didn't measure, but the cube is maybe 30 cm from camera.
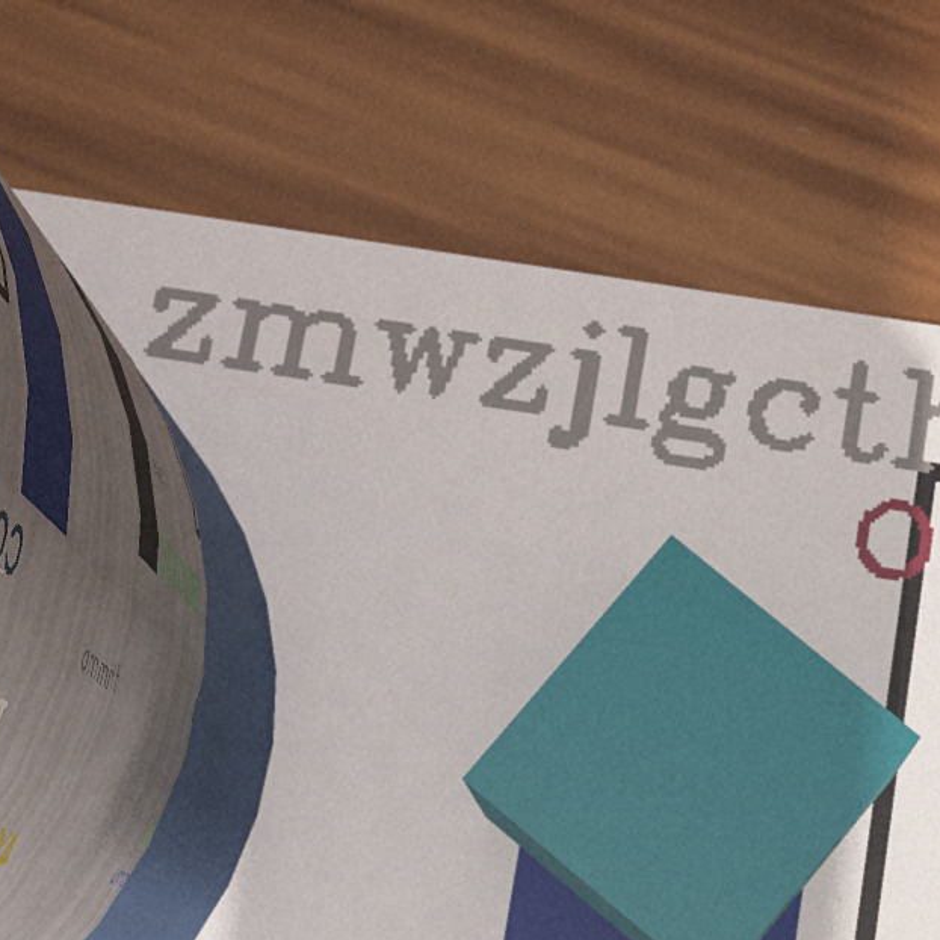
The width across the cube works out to 3 cm.
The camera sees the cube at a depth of 22 cm.
